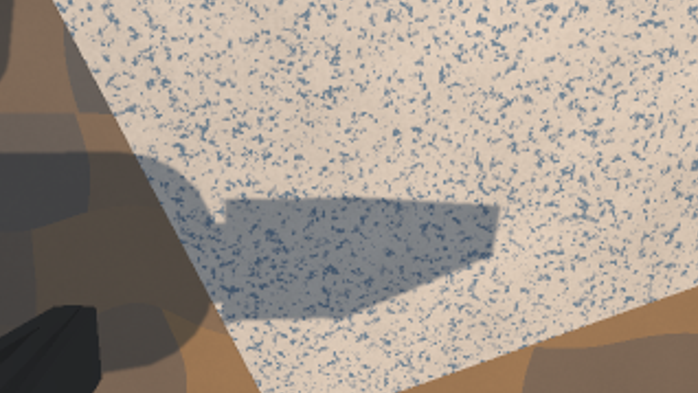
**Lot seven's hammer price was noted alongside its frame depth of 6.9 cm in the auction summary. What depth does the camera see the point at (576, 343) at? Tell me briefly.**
Estimated at 18.4 cm.

